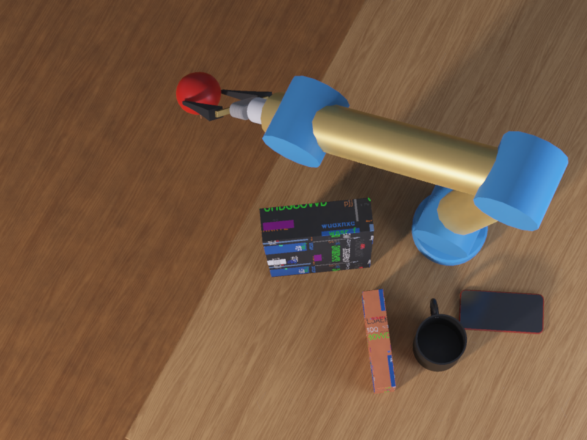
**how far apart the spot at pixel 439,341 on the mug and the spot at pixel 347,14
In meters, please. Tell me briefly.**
Looks like 1.36 metres.

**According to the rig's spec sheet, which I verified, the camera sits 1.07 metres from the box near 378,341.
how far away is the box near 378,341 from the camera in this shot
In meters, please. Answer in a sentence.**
The depth is 1.07 metres.

